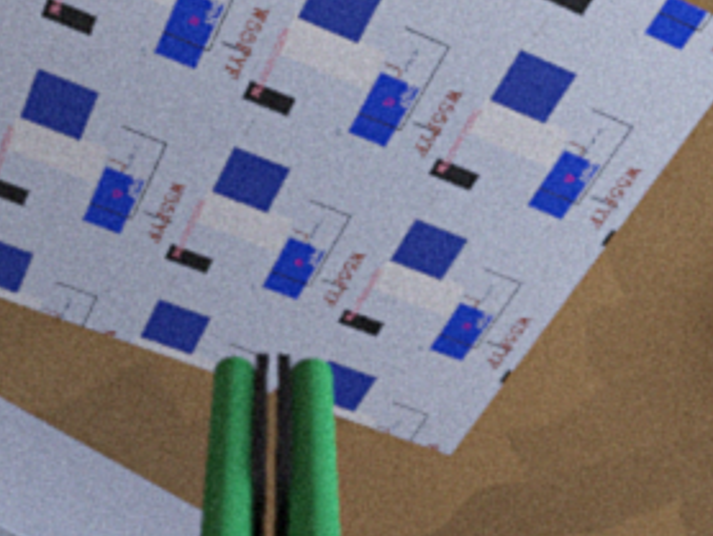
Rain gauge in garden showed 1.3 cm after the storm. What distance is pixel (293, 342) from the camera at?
approx. 46.1 cm

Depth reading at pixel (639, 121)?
approx. 41.6 cm

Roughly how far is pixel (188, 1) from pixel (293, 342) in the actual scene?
approx. 14.8 cm

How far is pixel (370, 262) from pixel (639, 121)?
approx. 10.9 cm

